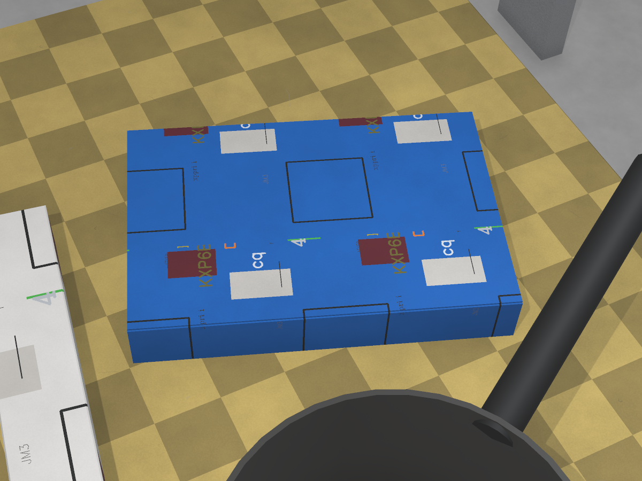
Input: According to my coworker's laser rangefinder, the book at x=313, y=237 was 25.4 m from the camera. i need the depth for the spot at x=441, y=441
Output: 21.1 in
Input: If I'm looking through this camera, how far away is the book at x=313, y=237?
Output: That 25.4 m doesn't fit this picture. I'd estimate 25.4 in.
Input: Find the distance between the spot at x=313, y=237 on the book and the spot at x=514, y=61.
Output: 9.5 in
